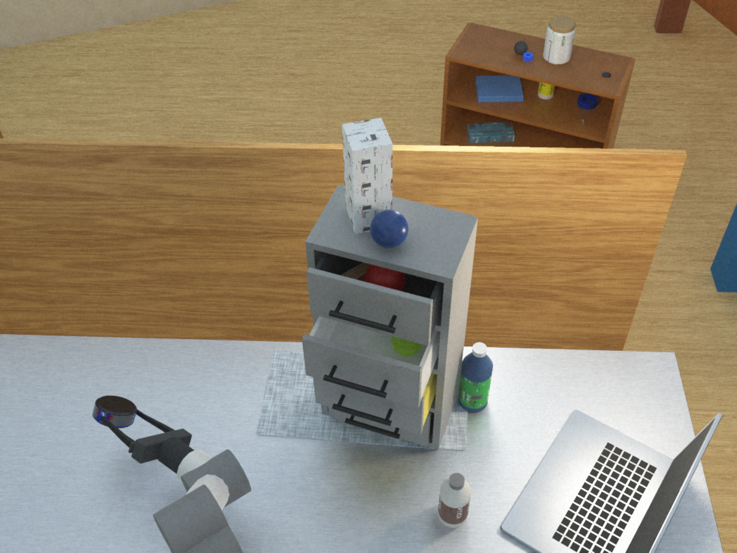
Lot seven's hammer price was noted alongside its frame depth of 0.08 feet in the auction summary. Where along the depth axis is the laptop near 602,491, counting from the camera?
6 feet.

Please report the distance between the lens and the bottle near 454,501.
5 feet.

